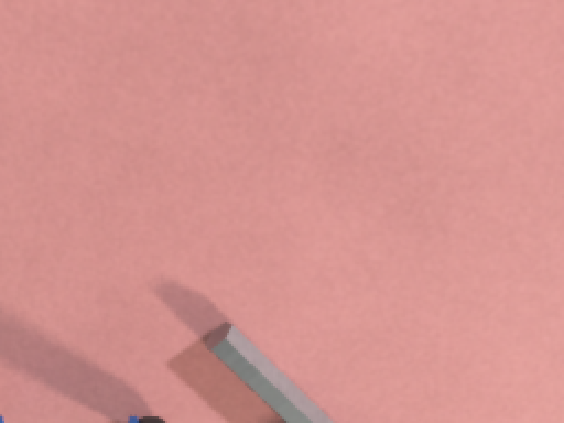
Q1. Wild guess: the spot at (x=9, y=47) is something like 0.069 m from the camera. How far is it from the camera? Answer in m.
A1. 0.099 m

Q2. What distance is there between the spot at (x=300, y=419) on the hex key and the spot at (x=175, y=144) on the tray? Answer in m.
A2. 0.037 m

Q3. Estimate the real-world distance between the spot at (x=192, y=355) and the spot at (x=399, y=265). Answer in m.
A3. 0.027 m

